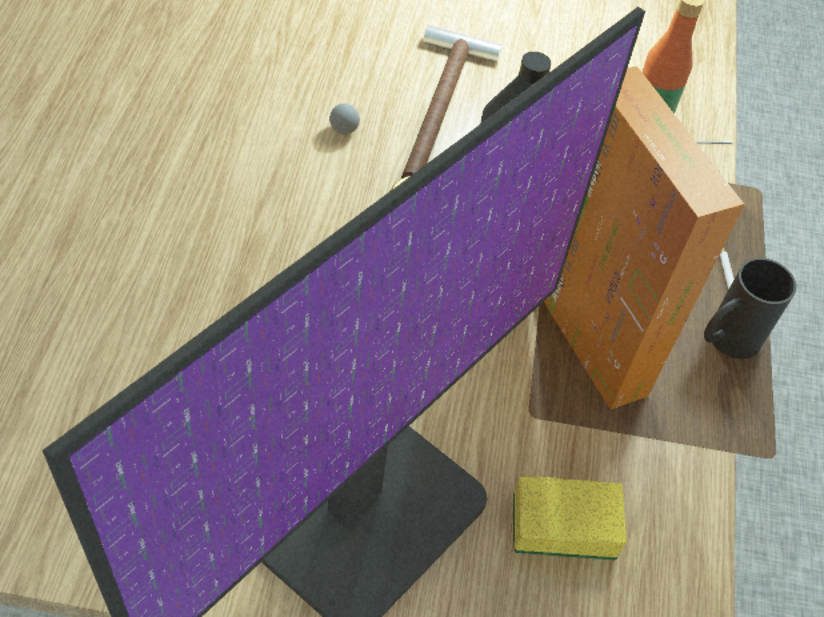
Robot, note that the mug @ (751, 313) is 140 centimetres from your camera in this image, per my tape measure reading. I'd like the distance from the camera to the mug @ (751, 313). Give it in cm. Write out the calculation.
Distance = 140.0 cm (from the question)
So the depth is 140.0 cm.
